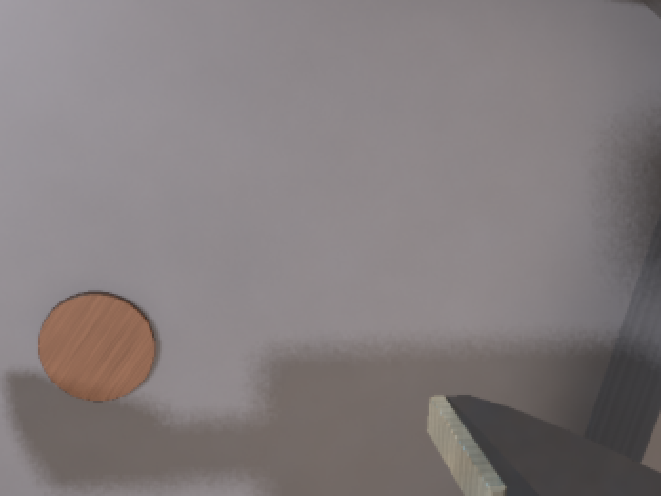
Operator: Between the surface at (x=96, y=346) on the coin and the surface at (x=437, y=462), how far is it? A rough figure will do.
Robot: 3 inches
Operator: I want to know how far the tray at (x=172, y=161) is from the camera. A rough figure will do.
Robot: 6 inches
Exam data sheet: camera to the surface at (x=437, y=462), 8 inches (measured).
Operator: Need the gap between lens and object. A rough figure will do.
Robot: 8 inches
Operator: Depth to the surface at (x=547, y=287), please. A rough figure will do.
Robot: 8 inches
